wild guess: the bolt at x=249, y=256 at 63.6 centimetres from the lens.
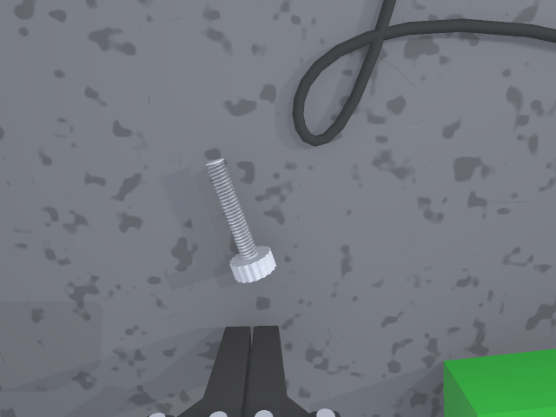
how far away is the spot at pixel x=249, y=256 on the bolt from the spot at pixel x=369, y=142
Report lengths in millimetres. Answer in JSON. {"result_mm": 53}
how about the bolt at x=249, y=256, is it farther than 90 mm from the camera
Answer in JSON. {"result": true}
